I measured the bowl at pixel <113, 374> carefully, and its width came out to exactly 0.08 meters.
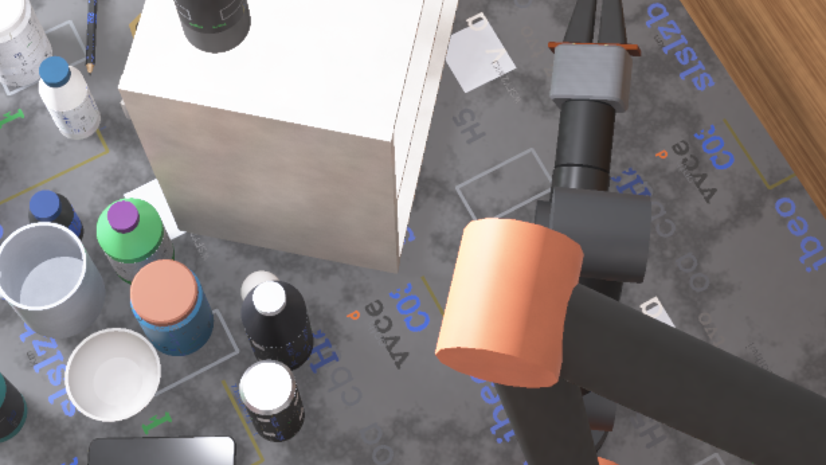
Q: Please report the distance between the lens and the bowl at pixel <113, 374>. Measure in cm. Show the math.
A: Actual size = 8.0 cm (your figure)
Opposite edges: (71, 354), (153, 394)
Size in pixels = √((153 - 71)² + (394 - 354)²) = 91 px
Focal length ≈ 1660 px
Distance from the camera = focal length · actual size / size in pixels = 1660 · 8.0 / 91 = 145.9 cm
